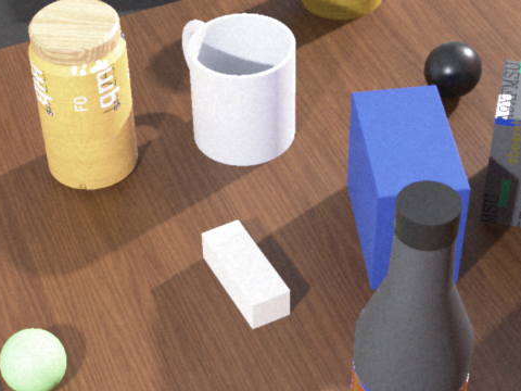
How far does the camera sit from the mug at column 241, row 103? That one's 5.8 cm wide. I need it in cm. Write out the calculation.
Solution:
Real size ≈ 5.8 cm (from the question)
Edges: (191, 90), (294, 90)
Size in pixels = 294 - 191 = 103 px
Focal length ≈ 1270 px
Depth = focal length * real size / size in pixels = 1270 * 5.8 / 103 = 71.5 cm
